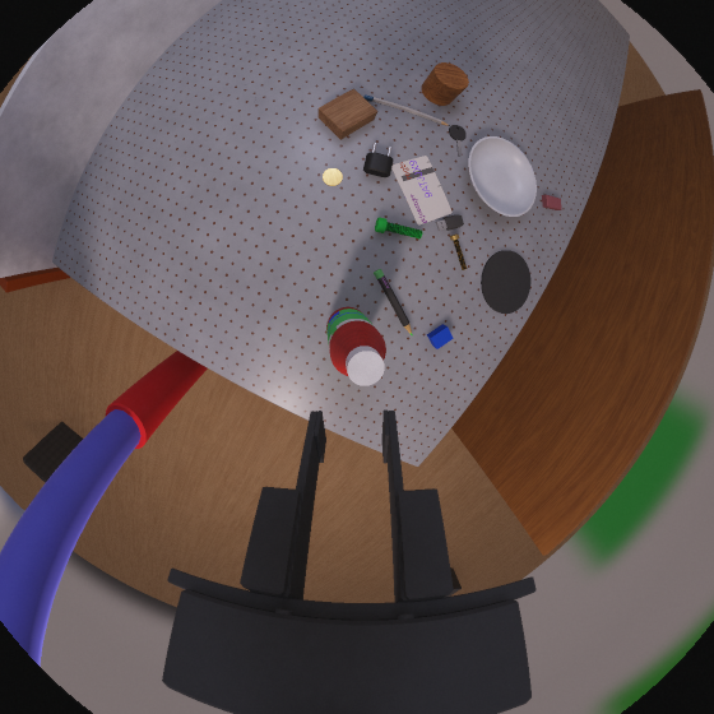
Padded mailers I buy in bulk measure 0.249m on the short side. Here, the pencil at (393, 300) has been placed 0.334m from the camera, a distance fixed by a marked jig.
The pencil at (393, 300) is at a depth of 0.334m.
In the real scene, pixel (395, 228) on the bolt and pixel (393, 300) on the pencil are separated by 0.088m, point to point.
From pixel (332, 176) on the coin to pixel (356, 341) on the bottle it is 0.209m.
